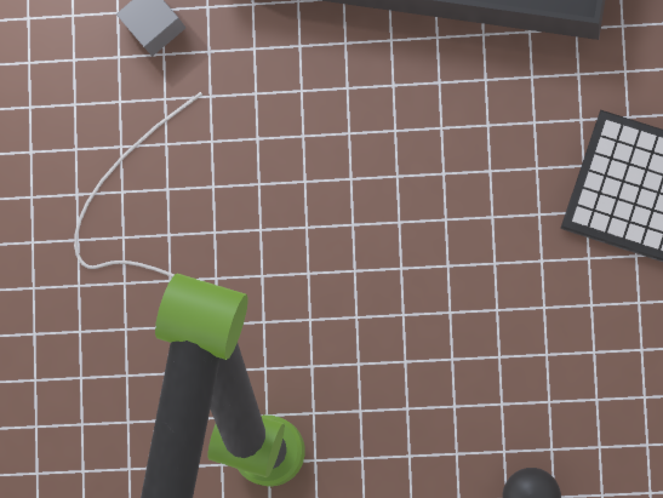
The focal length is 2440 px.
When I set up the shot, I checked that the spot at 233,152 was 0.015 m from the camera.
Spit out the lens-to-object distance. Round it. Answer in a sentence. Roughly 2.6 m. The 0.015 m figure must have the wrong number or unit.
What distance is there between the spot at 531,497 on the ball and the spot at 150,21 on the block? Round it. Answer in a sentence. They're about 0.6 m apart.
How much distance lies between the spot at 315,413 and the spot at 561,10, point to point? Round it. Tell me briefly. Somewhere around 0.5 m.
